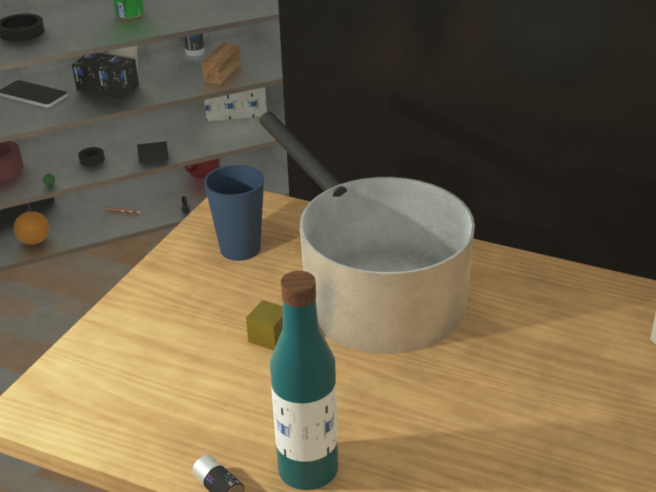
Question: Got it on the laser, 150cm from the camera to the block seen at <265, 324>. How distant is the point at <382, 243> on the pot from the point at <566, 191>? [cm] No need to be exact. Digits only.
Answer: 47

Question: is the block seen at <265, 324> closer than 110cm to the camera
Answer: no

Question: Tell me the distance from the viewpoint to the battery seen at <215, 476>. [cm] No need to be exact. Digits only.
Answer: 128

